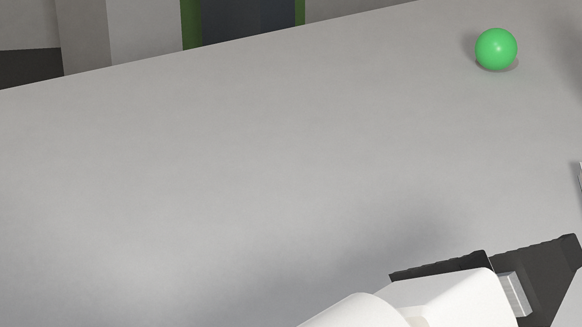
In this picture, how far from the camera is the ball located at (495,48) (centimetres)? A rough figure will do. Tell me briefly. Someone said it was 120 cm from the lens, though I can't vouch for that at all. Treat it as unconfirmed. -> I'd say 99 cm.
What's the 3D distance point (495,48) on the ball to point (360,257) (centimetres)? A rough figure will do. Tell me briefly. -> About 36 cm.
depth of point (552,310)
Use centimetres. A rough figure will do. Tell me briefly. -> Point (552,310) sits about 48 cm away.
